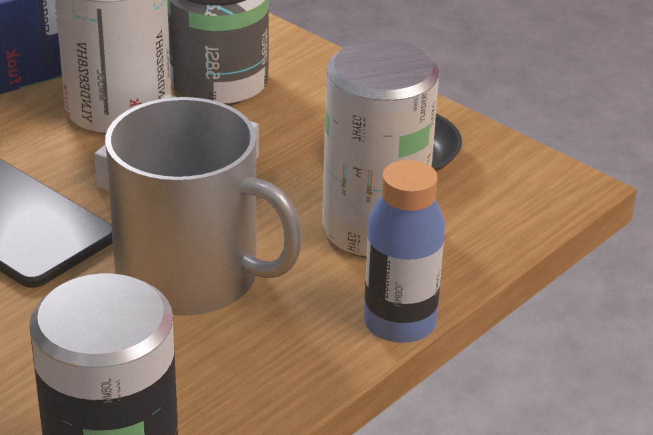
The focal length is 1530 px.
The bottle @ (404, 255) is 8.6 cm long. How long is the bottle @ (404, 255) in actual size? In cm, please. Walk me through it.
True size = 8.6 cm (as stated)
No estimate is needed, so the answer is 8.6 cm.
